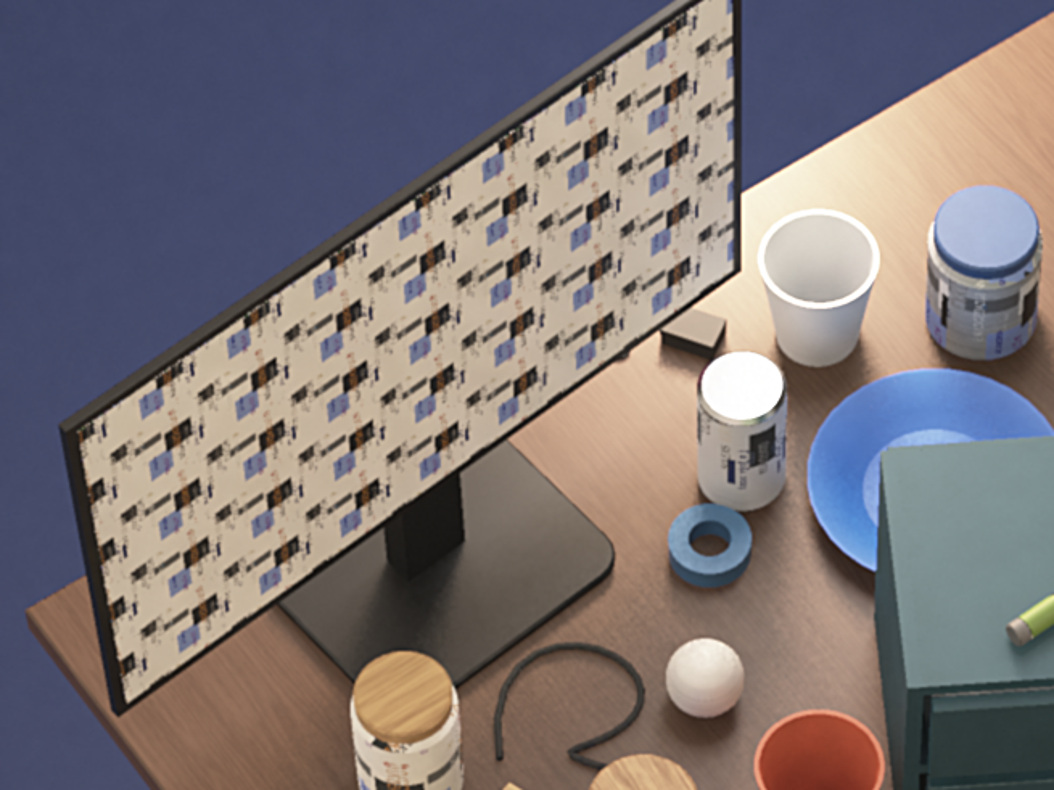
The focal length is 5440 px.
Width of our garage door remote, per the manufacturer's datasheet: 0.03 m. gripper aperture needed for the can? 0.06 m
